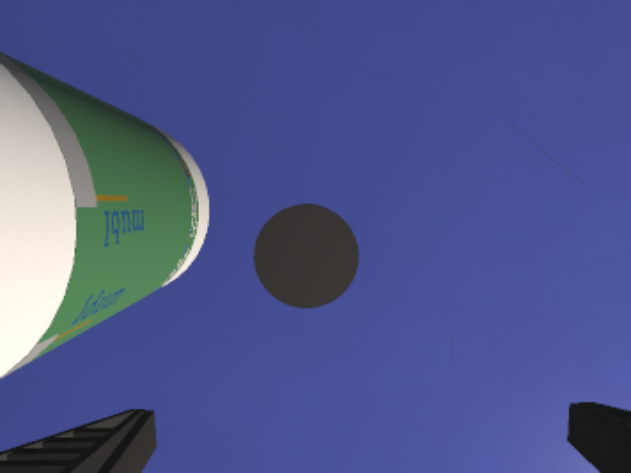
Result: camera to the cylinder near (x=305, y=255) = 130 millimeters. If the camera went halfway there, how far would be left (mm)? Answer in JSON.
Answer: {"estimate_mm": 65}
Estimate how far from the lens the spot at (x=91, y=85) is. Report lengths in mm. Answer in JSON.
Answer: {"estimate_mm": 153}
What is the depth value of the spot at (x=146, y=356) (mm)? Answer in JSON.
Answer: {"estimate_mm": 159}
